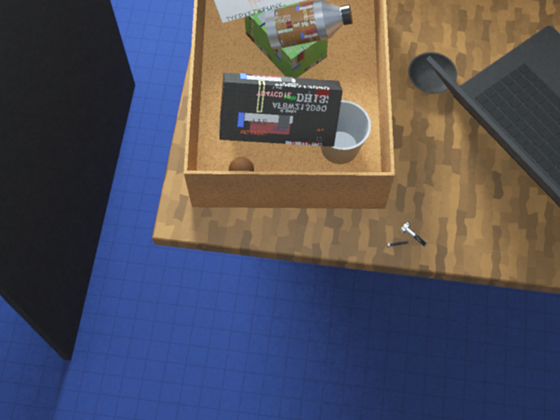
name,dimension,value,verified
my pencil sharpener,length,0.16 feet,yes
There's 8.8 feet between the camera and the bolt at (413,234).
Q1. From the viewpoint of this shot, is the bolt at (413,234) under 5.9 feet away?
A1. nope

